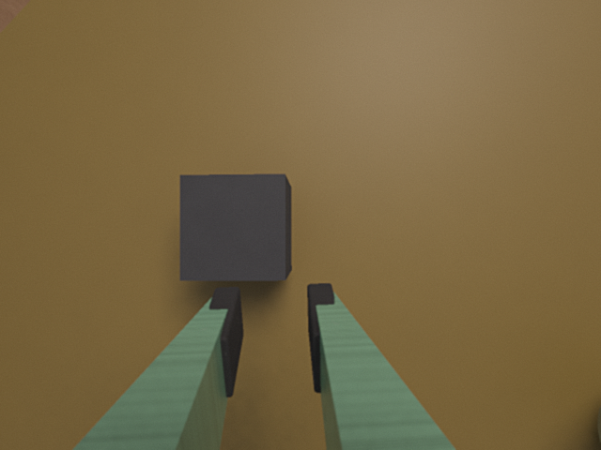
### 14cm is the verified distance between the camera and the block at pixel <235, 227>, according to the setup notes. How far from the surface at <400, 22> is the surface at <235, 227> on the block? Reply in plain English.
From the surface at <235, 227> on the block to the surface at <400, 22> it is 12.5cm.

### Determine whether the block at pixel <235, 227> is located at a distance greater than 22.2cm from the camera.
no

